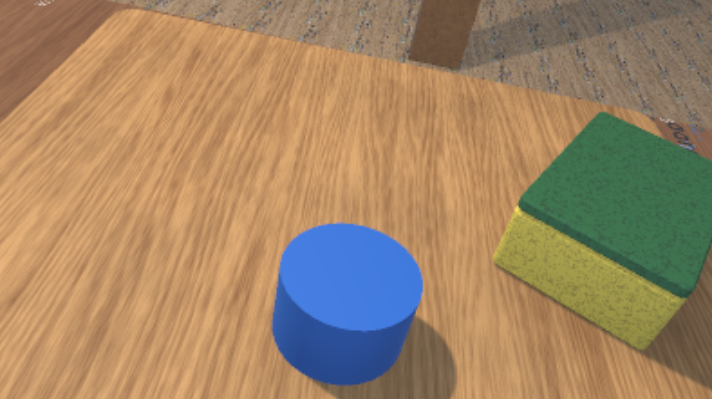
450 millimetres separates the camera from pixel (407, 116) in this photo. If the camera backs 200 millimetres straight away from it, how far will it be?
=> 650 millimetres
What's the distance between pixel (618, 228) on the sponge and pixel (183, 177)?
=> 243 millimetres
